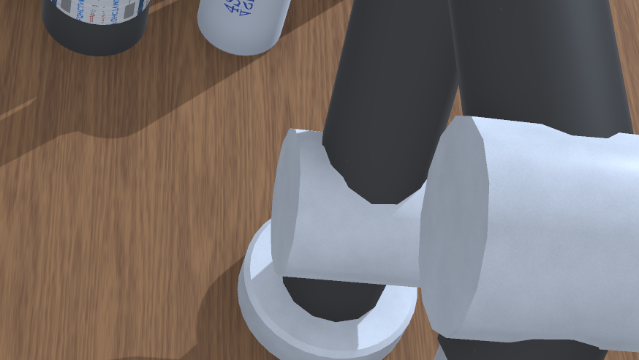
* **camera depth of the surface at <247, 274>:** 0.96 m
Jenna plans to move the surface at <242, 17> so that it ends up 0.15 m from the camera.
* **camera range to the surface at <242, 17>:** 1.07 m
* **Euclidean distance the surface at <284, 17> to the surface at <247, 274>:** 0.26 m
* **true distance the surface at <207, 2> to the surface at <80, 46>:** 0.11 m
